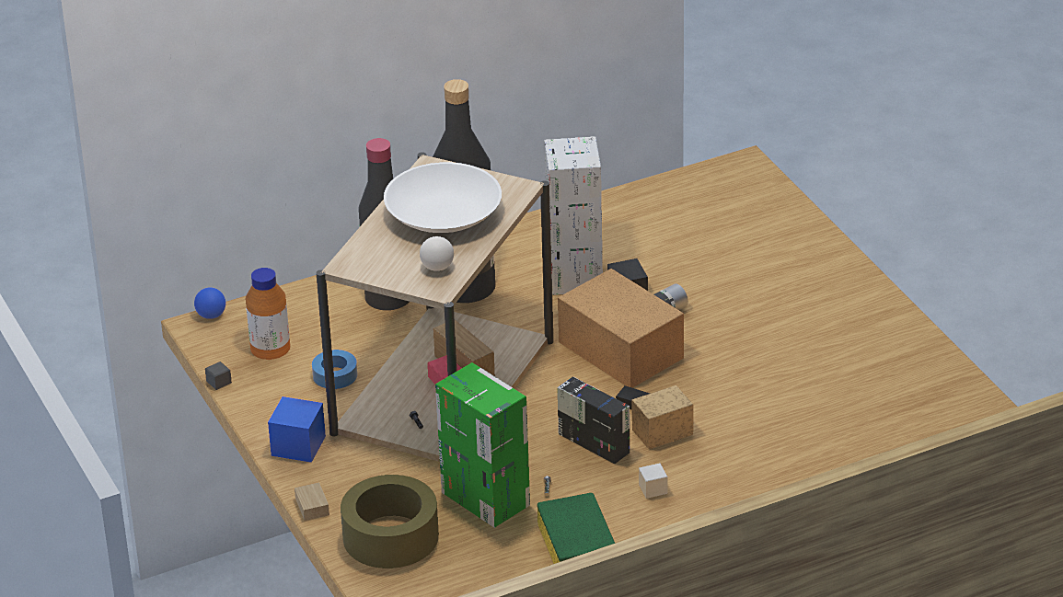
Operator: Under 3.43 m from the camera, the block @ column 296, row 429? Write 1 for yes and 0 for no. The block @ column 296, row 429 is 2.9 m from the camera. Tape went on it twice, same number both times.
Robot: 1
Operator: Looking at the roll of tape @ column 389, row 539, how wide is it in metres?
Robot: 0.09 m wide.
